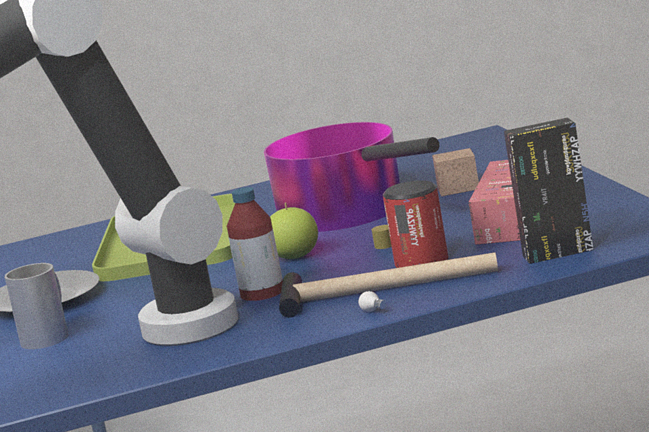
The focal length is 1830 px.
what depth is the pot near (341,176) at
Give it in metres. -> Somewhere near 2.71 meters.
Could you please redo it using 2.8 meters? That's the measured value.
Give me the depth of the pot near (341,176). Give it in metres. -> The depth is 2.8 meters.
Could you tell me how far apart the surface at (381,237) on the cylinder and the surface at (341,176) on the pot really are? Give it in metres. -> Straight line: 0.16 meters.
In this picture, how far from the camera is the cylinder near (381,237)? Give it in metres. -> 2.68 meters.
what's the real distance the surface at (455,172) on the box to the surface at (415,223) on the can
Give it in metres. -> Straight line: 0.38 meters.
